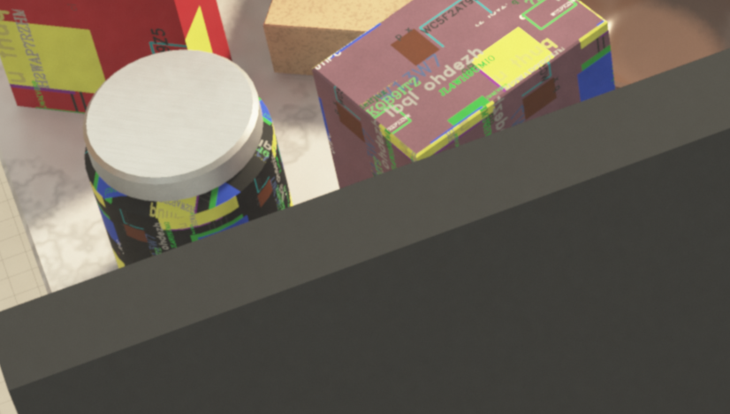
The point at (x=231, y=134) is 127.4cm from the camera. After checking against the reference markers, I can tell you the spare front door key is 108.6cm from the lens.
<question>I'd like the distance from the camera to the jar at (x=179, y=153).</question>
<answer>127.1cm</answer>
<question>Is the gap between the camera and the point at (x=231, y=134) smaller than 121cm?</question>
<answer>nope</answer>
